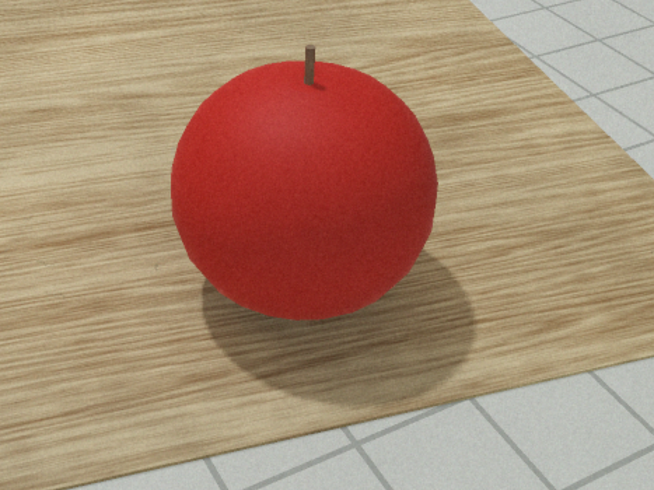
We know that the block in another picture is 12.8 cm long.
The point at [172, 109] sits 36.1 cm from the camera.
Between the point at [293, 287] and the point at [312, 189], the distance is 2.7 cm.
